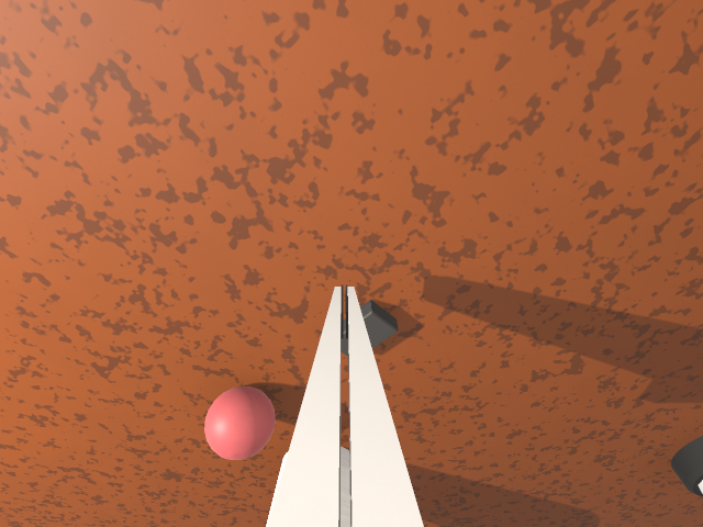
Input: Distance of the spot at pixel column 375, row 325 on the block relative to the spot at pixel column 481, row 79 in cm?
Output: It comes to 12.5 centimetres.
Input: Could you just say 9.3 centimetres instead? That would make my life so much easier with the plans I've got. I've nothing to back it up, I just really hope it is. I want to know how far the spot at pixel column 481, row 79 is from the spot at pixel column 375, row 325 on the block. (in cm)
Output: Around 12.5 centimetres, point to point.
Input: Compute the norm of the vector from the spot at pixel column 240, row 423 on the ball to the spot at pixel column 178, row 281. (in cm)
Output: They're about 8.9 centimetres apart.
